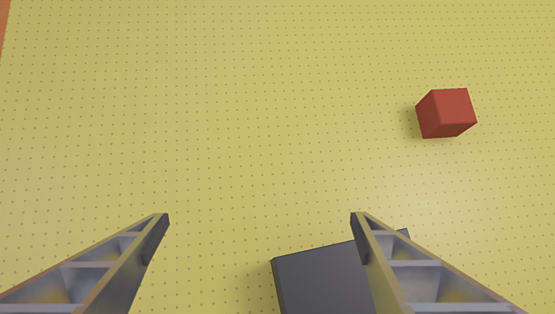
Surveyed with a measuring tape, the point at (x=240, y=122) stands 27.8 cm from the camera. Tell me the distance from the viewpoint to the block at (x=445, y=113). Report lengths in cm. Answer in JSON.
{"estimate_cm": 26.3}
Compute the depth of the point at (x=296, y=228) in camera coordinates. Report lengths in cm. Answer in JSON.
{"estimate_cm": 25.5}
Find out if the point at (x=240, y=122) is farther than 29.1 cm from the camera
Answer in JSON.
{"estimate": false}
